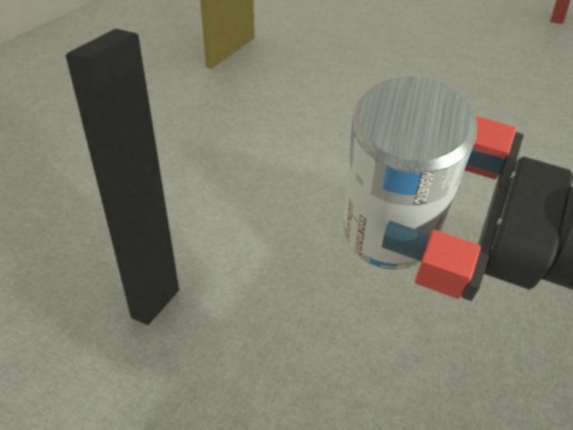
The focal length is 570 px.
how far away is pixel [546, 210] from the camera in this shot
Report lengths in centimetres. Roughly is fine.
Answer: 31
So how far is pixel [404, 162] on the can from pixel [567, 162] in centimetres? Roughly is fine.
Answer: 191
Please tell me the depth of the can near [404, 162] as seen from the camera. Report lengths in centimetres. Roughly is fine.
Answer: 29
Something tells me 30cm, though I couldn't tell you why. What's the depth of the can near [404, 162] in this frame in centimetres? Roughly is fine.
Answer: 29
